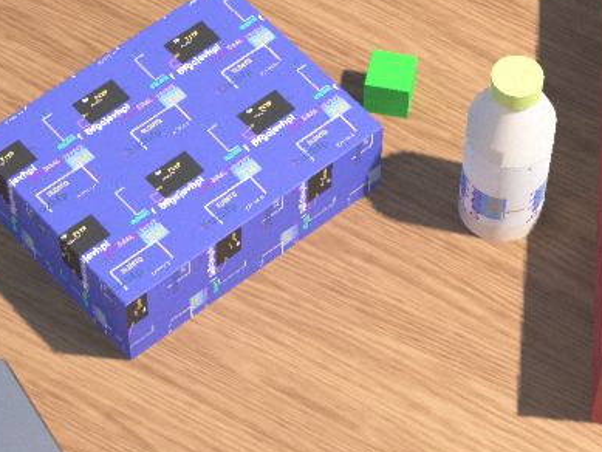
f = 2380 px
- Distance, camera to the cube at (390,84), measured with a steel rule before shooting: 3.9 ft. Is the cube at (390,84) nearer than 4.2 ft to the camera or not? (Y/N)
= Y
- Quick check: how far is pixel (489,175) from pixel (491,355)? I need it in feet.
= 0.3
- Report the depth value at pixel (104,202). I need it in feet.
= 3.7
